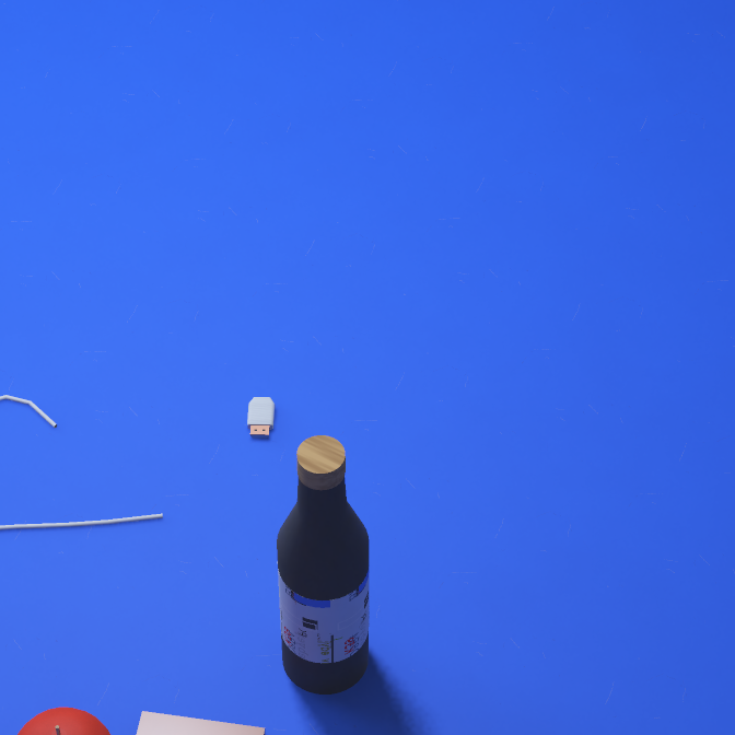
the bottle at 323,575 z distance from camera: 1.45 m
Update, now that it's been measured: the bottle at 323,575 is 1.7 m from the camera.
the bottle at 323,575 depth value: 1.7 m
